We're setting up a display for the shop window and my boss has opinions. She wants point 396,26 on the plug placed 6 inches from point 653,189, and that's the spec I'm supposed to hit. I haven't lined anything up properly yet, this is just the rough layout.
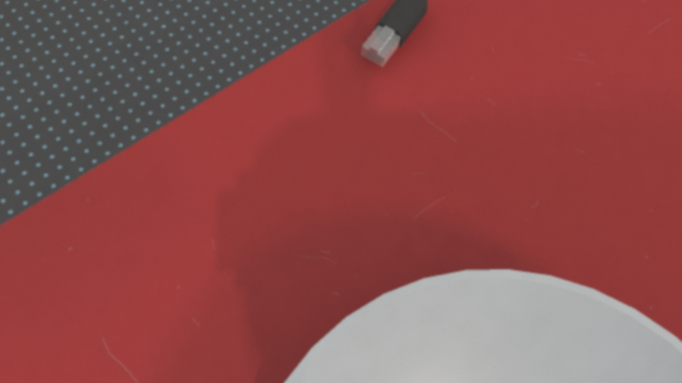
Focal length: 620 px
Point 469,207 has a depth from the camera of 10.3 inches.
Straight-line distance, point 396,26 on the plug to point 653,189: 5.3 inches.
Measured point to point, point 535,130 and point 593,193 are 1.5 inches apart.
